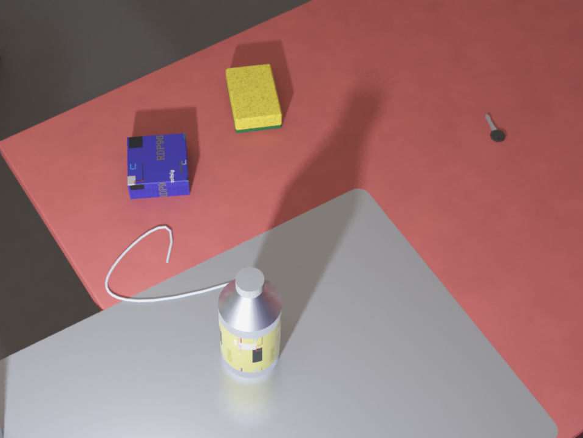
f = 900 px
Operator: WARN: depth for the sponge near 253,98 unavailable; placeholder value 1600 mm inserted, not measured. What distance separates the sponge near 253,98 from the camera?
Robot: 1247 mm.
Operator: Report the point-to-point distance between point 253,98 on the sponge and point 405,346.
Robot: 412 mm.
